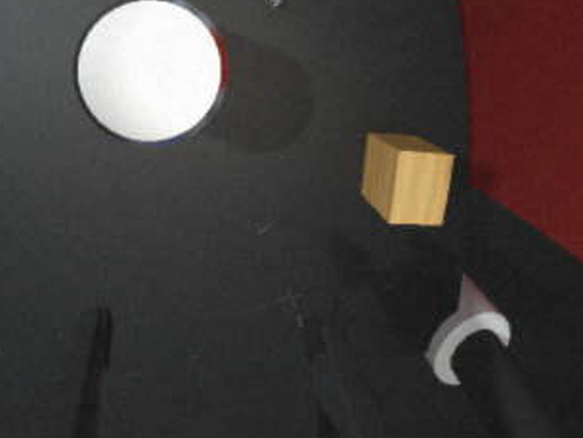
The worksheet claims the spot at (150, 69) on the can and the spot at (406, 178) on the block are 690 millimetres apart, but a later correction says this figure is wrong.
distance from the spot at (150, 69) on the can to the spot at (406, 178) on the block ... 171 millimetres
